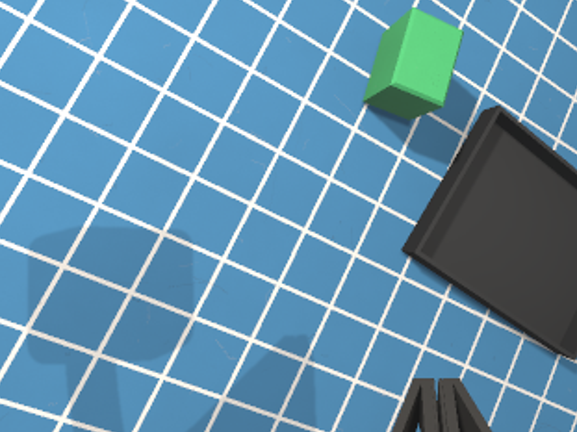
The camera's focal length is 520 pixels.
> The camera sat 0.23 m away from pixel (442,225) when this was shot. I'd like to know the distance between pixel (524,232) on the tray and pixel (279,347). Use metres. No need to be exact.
0.13
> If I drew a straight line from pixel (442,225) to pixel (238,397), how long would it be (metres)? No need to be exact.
0.11
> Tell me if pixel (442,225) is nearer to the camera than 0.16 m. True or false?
False
